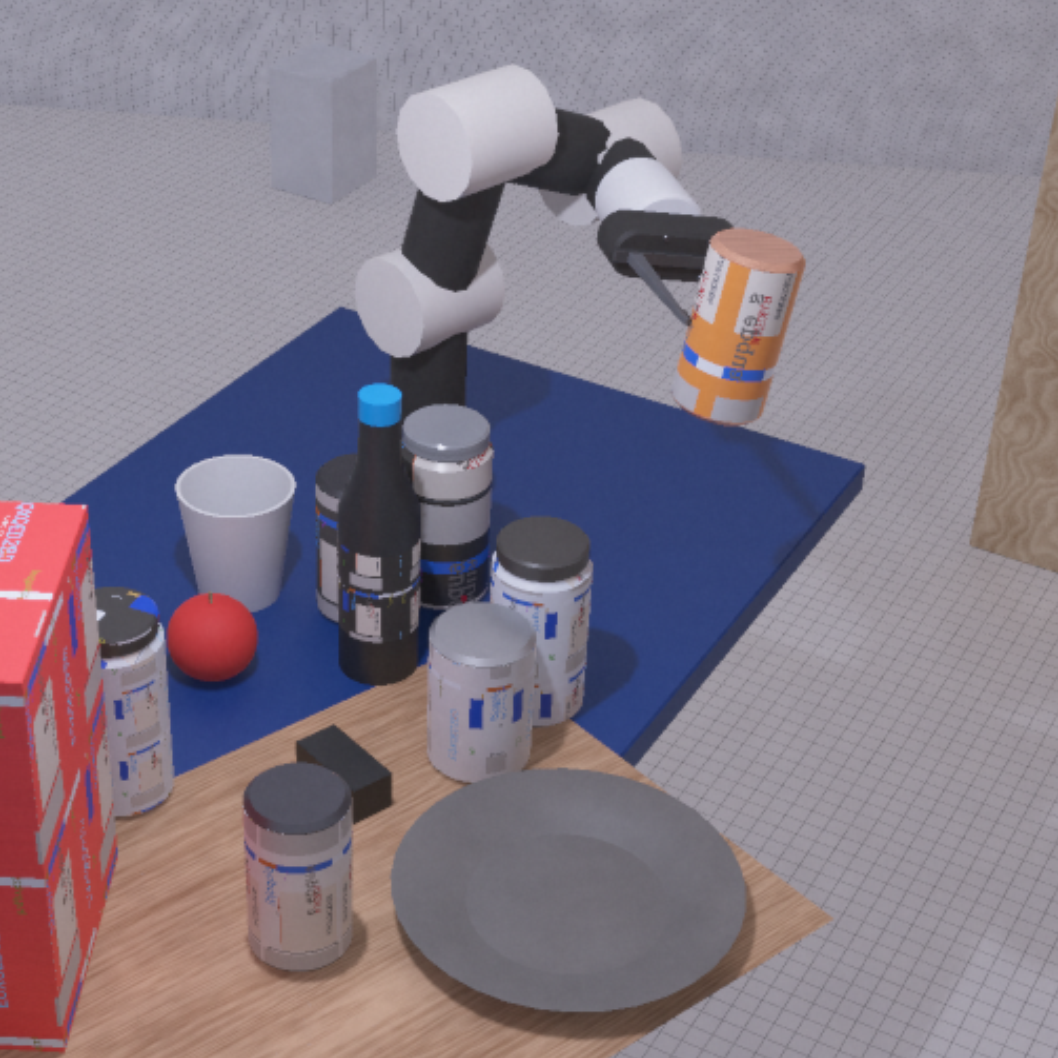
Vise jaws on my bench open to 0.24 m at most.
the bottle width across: 0.06 m
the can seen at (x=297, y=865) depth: 1.26 m
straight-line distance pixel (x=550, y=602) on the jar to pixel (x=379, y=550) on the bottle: 0.13 m
